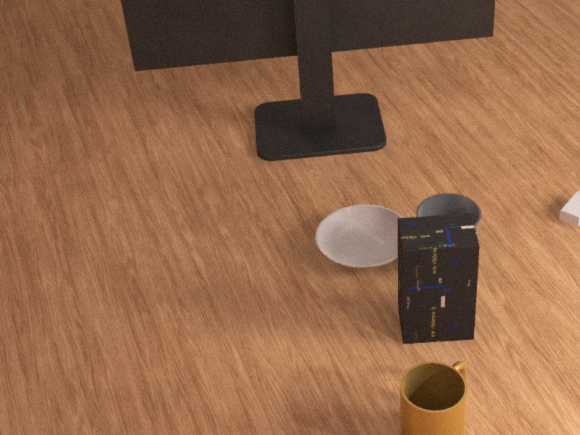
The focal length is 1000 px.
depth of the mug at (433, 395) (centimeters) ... 122
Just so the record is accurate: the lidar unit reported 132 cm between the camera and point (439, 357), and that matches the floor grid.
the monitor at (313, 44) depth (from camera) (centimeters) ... 161
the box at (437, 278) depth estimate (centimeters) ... 127
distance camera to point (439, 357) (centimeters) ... 132
